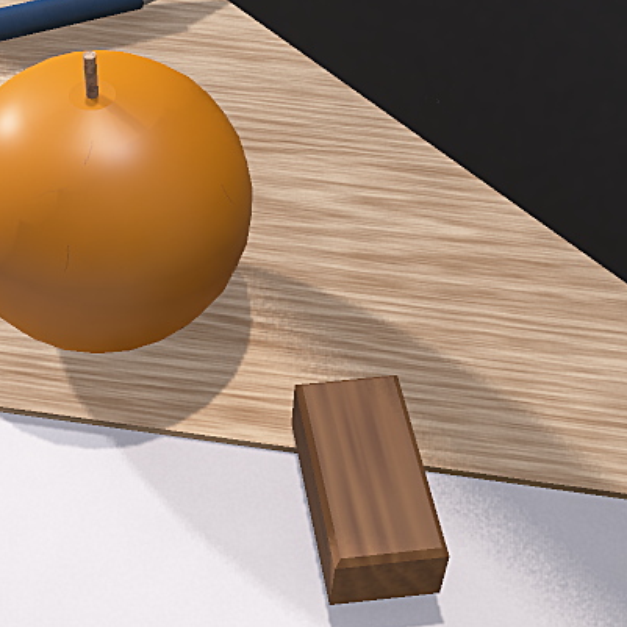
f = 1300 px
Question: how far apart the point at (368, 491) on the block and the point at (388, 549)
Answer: 1.2cm

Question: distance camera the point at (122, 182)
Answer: 24.3cm

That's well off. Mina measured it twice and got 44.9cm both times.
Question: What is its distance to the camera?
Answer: 44.9cm

